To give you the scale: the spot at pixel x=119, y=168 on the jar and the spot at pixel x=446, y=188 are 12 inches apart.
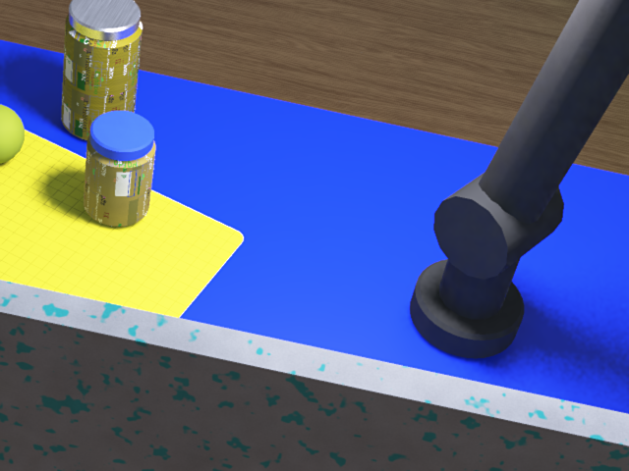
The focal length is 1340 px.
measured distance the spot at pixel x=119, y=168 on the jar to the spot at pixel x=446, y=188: 12 inches.
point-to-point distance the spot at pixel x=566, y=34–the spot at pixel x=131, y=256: 15 inches.
